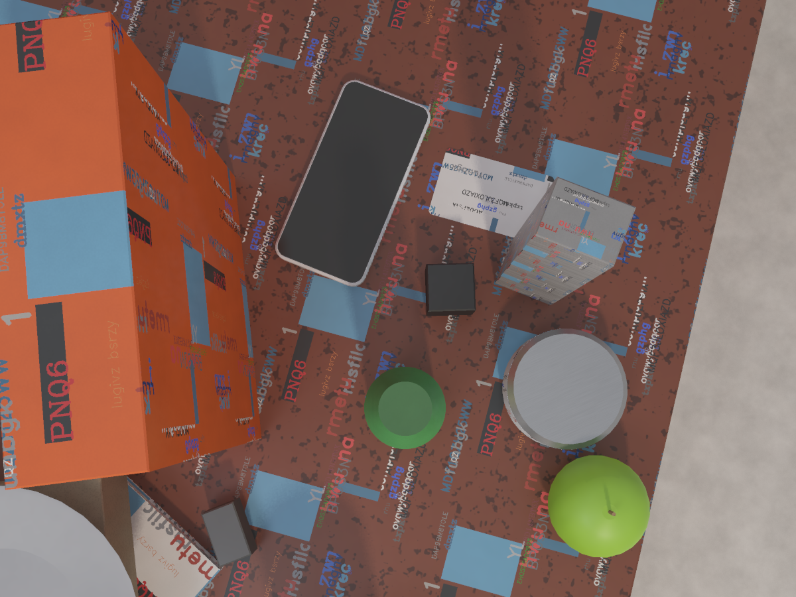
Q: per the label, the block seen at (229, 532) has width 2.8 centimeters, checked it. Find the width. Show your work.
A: Real size = 2.8 cm (your figure)
So the width is 2.8 cm.
